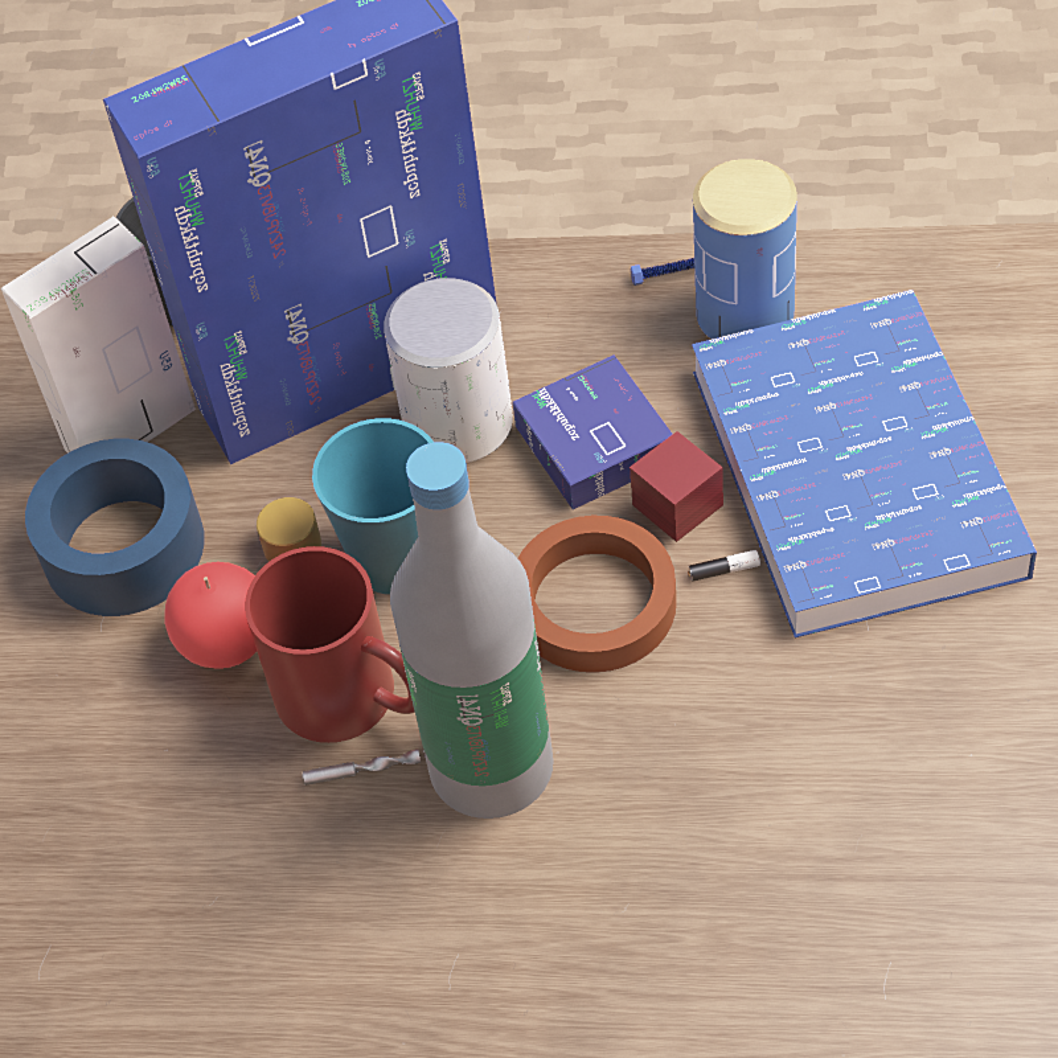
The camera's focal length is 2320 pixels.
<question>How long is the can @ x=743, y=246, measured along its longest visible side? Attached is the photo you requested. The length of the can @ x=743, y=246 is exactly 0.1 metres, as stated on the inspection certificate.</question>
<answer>From what you told me, 0.1 metres.</answer>
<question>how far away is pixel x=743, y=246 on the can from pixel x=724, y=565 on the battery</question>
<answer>Straight line: 0.18 metres.</answer>
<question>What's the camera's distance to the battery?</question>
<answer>1.28 metres from the camera.</answer>
